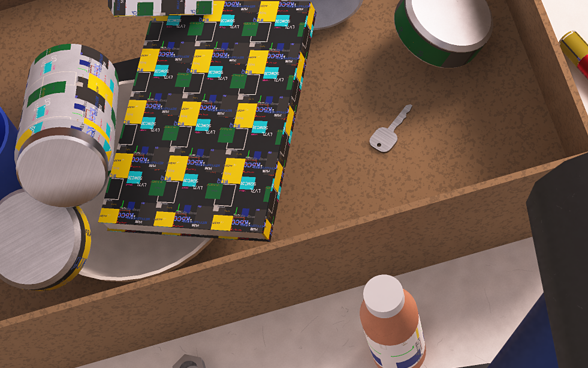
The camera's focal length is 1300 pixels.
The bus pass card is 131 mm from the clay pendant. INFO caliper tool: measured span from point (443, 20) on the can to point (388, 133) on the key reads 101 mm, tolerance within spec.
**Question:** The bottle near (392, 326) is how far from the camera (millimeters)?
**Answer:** 886 mm

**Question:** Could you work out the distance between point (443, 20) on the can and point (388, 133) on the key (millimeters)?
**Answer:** 101 mm

